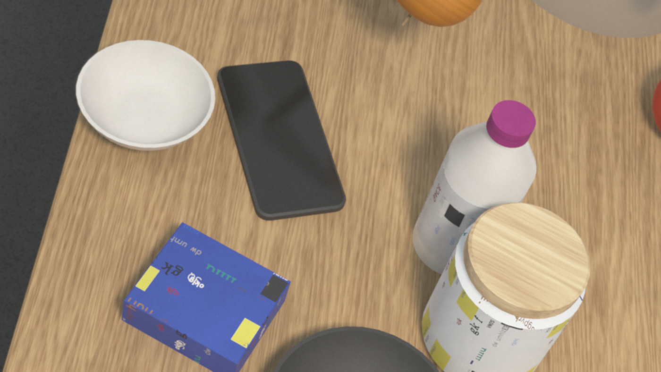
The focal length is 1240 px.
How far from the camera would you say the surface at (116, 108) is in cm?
94.3 cm

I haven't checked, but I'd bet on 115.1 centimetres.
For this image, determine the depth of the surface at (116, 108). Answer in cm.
94.3 cm

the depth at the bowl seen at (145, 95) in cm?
95.5 cm

